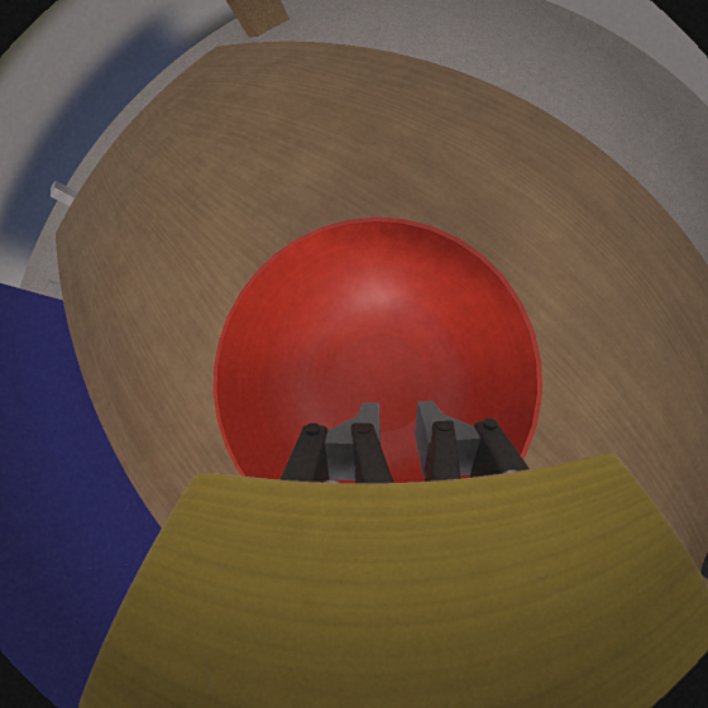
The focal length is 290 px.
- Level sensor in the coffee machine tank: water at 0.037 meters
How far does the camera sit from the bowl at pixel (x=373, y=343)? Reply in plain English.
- The range from the camera to the bowl at pixel (x=373, y=343) is 0.211 meters.
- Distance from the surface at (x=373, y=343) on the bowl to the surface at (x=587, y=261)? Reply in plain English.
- The Euclidean distance from the surface at (x=373, y=343) on the bowl to the surface at (x=587, y=261) measures 0.204 meters.
